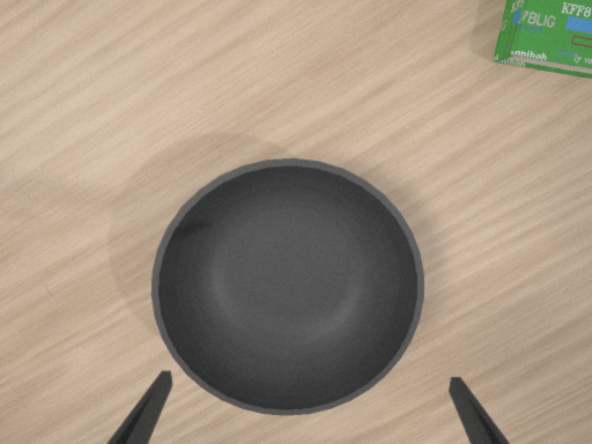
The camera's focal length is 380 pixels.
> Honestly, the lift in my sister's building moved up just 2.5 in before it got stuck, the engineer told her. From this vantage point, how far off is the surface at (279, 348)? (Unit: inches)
7.7 in
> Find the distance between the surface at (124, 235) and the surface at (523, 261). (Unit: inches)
8.1 in
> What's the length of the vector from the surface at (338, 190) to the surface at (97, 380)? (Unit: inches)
6.5 in
